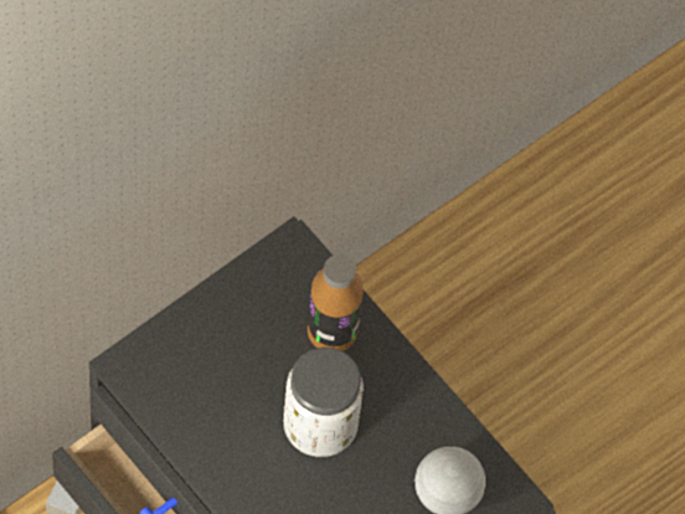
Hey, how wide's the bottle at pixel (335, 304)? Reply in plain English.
5 centimetres wide.
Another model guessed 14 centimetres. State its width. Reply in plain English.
Approximately 5 centimetres.
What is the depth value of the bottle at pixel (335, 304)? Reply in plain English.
That's 348 centimetres.
